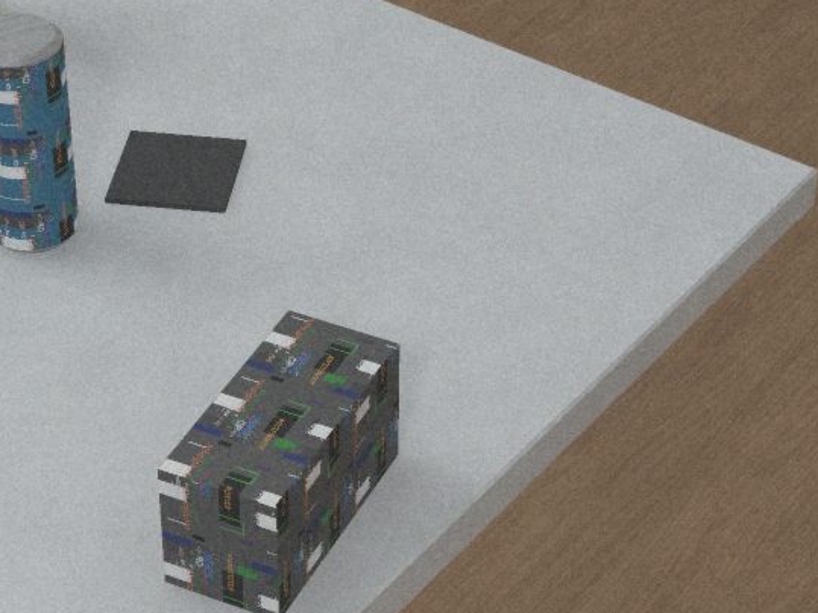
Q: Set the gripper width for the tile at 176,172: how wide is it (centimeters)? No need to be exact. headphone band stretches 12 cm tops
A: 7
